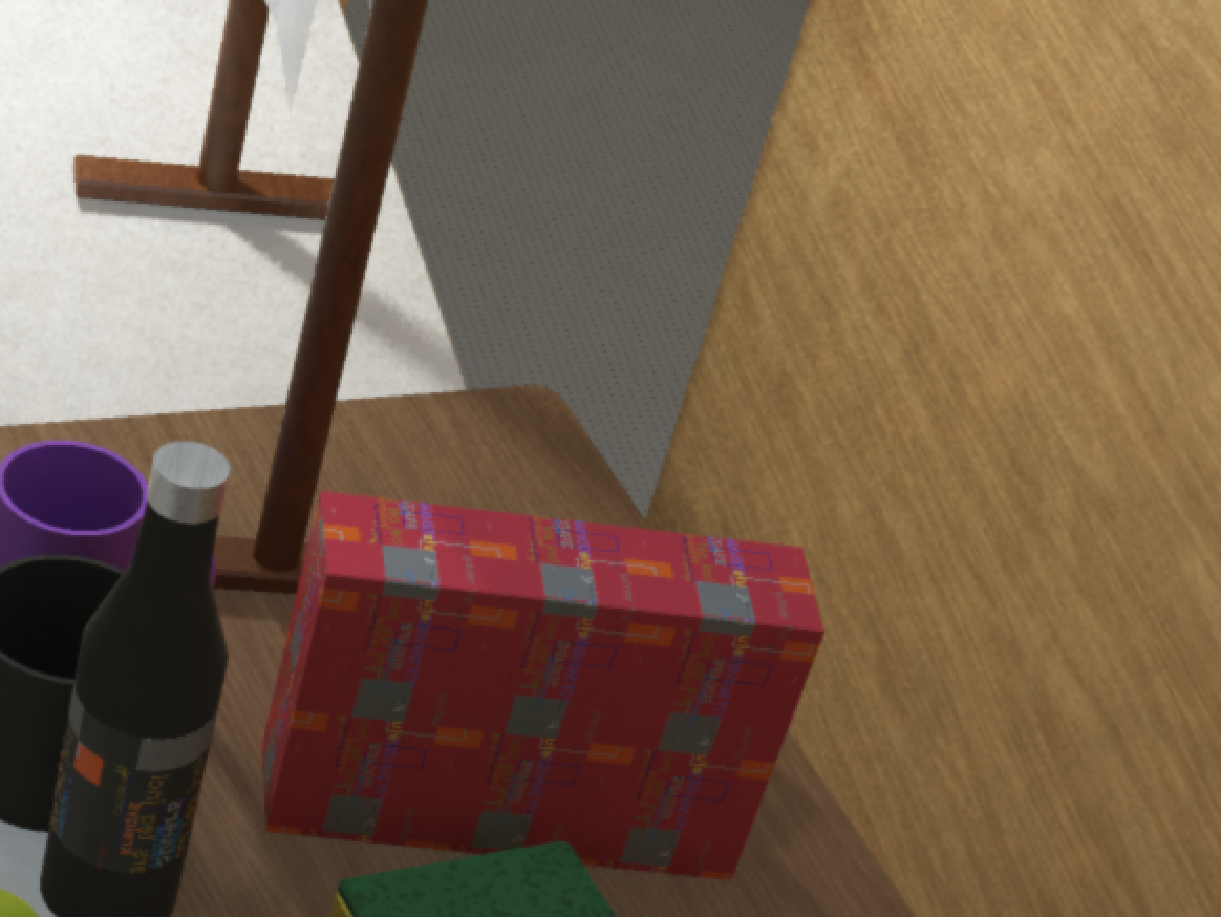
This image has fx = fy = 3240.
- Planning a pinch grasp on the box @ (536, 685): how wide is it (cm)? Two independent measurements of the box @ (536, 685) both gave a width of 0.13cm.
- About 15cm, going by the photo. Is 0.13cm a typo?
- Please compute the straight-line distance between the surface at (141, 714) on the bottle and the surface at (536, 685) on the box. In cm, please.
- about 19cm
